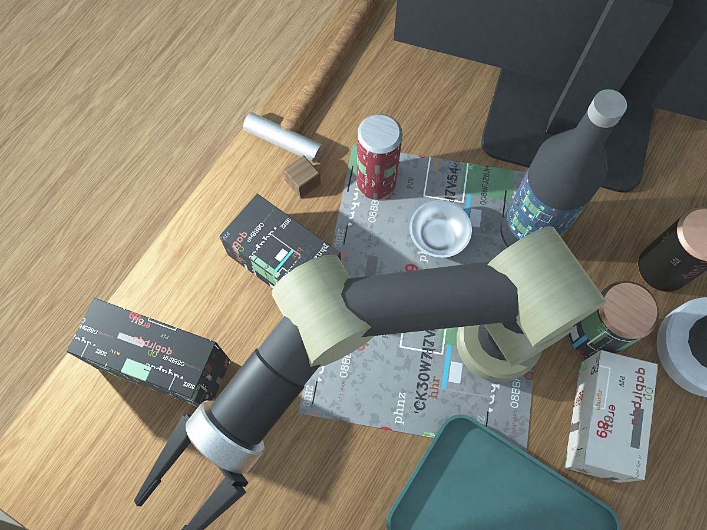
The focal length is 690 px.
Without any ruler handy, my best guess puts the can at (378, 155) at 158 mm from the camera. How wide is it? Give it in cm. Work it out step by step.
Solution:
Depth ≈ 82.3 cm
Endpoints: (357, 156), (399, 157)
Apparent size = √((399 − 357)² + (157 − 156)²) = 42 px
Physical size = depth × apparent size / focal length = 82.3 × 42 / 690 = 5.0 cm
